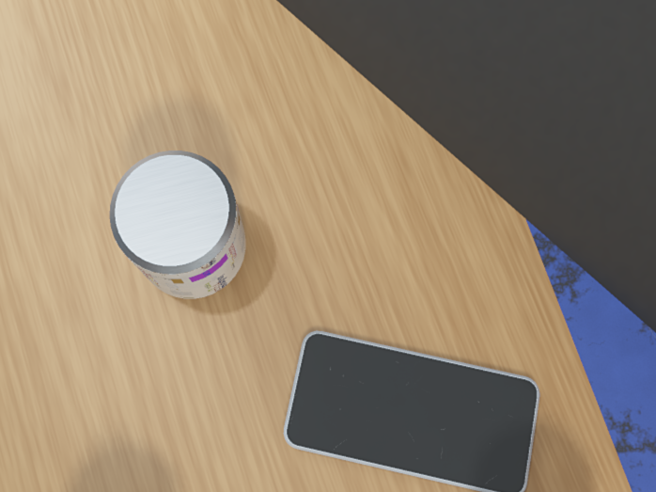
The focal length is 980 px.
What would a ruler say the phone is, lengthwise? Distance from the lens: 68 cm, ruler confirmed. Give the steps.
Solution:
Distance = 68.0 cm, as given
Endpoints: (292, 387), (531, 440)
Size in pixels = √((531 − 292)² + (440 − 387)²) = 245 px
True size = distance × size in pixels / focal length = 68.0 × 245 / 980 = 17.0 cm
